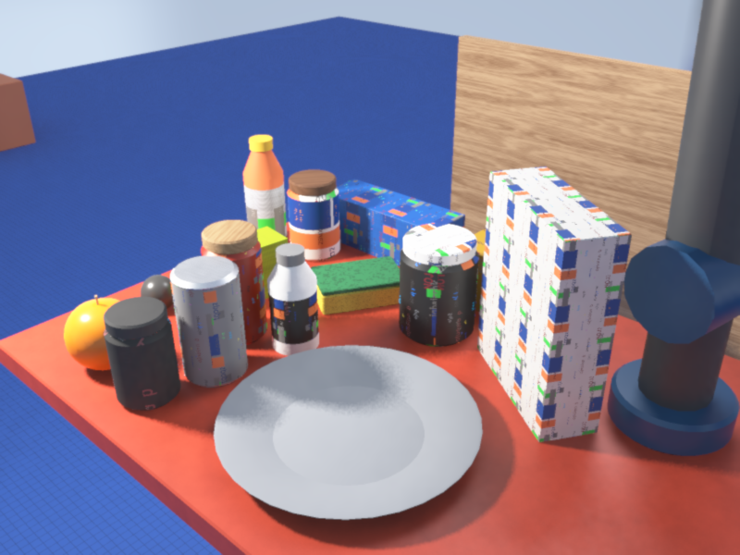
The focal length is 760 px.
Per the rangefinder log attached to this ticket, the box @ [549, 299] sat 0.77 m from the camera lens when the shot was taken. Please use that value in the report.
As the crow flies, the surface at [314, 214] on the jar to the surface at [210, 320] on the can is 0.35 m.
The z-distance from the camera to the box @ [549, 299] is 0.77 m.
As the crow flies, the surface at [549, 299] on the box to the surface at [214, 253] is 0.42 m.
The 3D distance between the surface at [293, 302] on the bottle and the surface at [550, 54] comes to 0.8 m.
